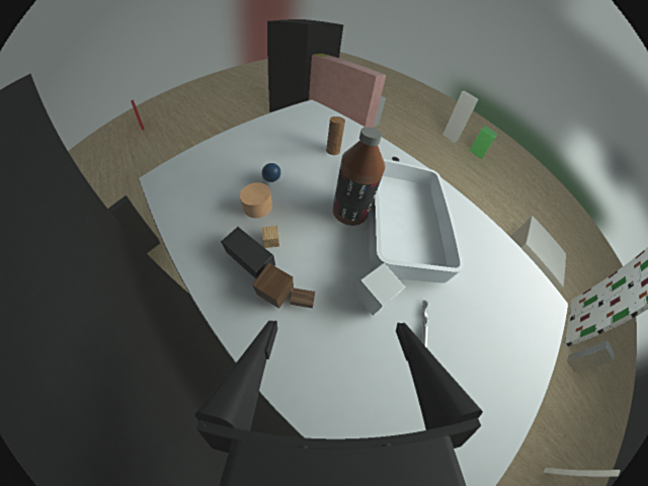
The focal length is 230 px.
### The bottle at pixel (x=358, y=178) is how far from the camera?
around 326 millimetres

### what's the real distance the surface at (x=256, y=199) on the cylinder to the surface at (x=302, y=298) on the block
around 185 millimetres

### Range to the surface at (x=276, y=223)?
around 408 millimetres

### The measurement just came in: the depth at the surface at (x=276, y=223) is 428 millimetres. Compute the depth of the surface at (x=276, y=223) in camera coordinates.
428 millimetres

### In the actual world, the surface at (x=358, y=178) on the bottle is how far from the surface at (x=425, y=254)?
around 199 millimetres

